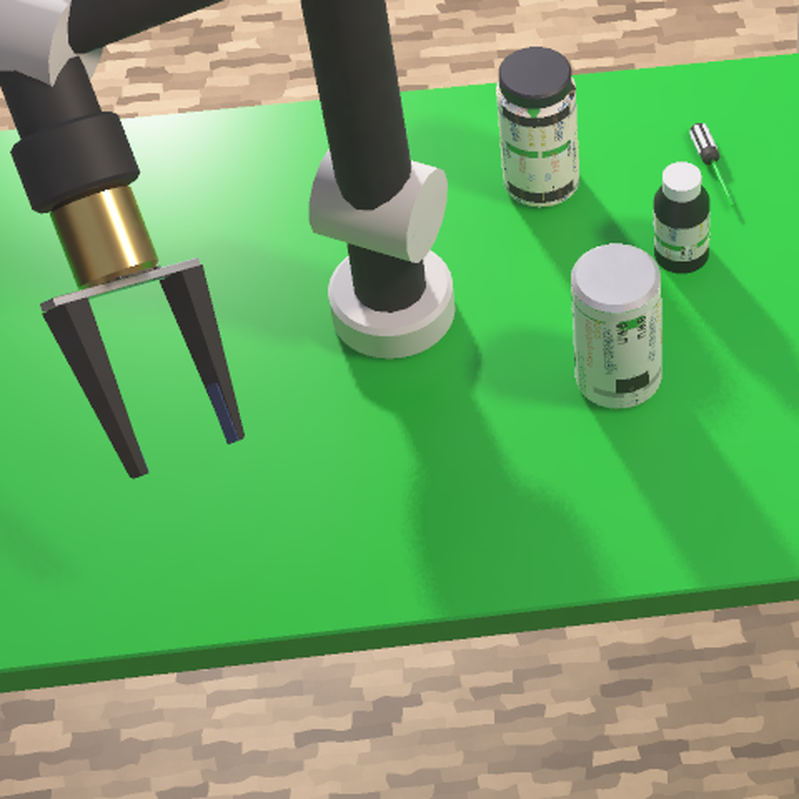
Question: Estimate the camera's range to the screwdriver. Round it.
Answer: 7 feet.

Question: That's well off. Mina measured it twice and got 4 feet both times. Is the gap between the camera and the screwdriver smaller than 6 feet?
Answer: Yes.

